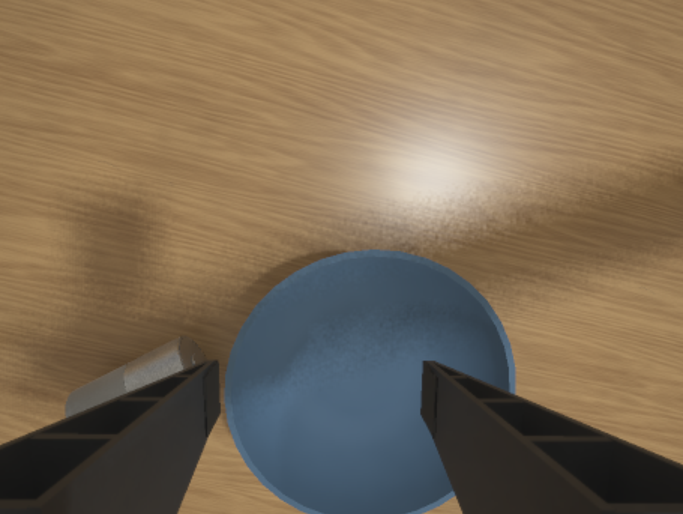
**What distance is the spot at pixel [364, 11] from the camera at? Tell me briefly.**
Maybe 21.1 centimetres.

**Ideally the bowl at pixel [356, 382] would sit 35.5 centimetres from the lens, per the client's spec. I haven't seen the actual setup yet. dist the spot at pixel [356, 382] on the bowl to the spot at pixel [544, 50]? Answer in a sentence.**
I'd say 18.8 centimetres.

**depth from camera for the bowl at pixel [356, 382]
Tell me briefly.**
22.6 centimetres or so.

